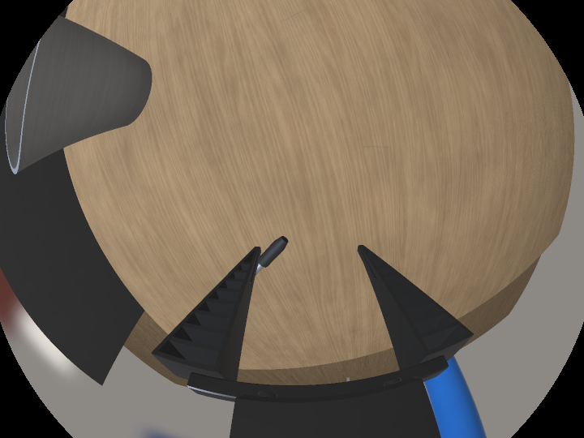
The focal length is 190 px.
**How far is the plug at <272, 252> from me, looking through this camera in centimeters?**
14.1

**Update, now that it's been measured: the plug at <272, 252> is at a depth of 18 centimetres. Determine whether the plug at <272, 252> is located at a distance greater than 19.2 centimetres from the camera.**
nope

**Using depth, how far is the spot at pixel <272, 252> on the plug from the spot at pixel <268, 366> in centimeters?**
31.4

